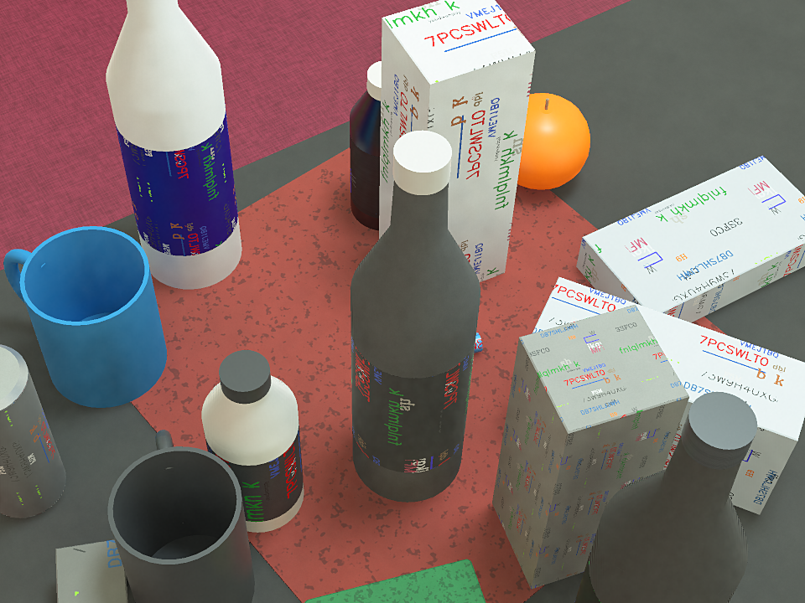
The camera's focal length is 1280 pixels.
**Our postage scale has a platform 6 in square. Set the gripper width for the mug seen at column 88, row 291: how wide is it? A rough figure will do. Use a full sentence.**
The true width of the mug seen at column 88, row 291 is 3 in.

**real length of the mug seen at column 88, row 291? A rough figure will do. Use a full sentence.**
The true length of the mug seen at column 88, row 291, not its pixel size, is 5 in.

